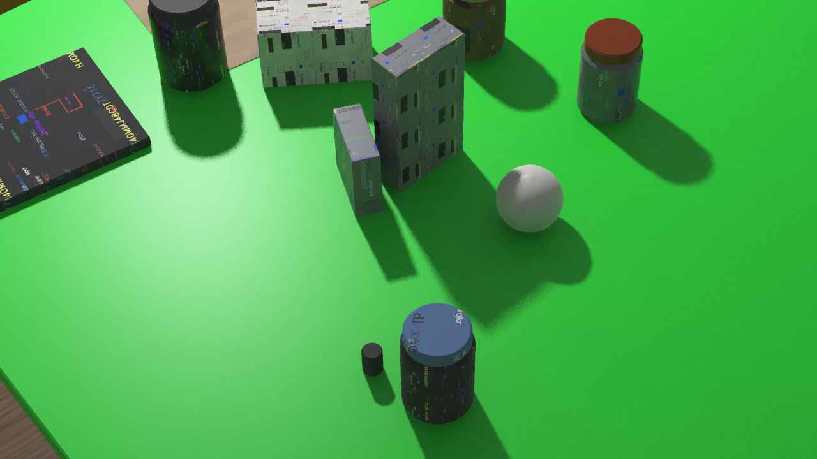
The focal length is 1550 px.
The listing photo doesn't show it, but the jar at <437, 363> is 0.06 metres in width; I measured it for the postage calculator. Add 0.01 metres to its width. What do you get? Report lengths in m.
0.07
